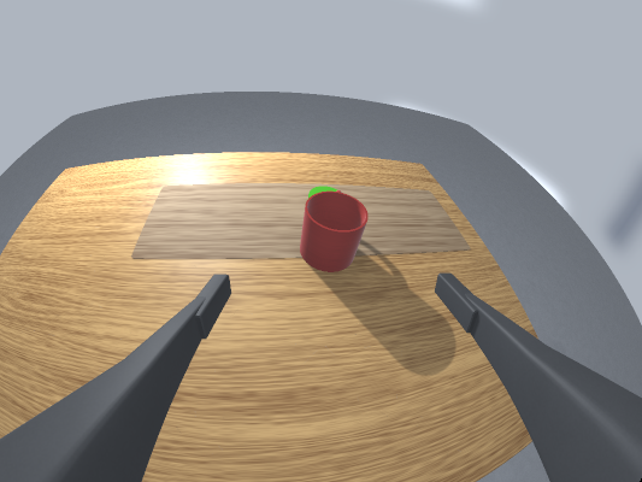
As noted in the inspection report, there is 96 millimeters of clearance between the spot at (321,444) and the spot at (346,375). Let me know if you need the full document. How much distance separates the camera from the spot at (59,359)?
Approx. 203 millimeters.

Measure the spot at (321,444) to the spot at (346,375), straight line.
96 millimeters.

